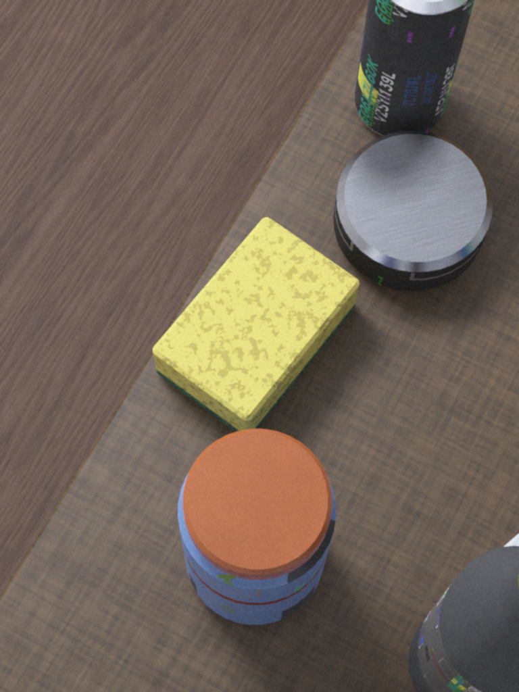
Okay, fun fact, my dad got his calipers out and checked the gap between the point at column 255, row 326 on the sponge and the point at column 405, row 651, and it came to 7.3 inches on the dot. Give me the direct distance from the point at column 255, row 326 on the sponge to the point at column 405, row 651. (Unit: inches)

I get 7.3 inches.

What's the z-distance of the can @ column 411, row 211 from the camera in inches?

29.9 inches from the camera.

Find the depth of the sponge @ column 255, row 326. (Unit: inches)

The camera is 28.9 inches from the sponge @ column 255, row 326.

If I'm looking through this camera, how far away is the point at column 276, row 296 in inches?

The depth is 29.2 inches.

